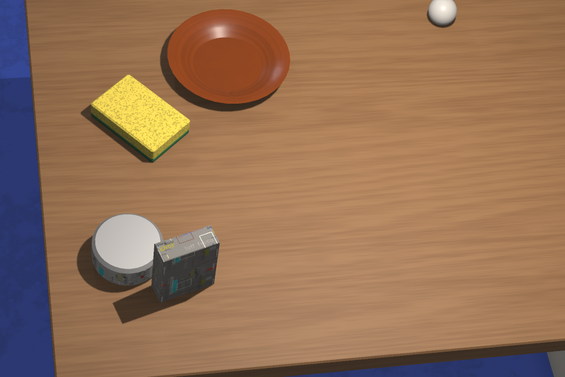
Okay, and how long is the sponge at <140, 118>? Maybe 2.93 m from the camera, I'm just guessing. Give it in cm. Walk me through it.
Distance from the camera ≈ 182.2 cm
Endpoints: (106, 91), (174, 144)
Apparent size = √((174 - 106)² + (144 - 91)²) = 86 px
Focal length ≈ 1430 px
Physical size = distance from the camera · apparent size / focal length = 182.2 · 86 / 1430 = 11.0 cm
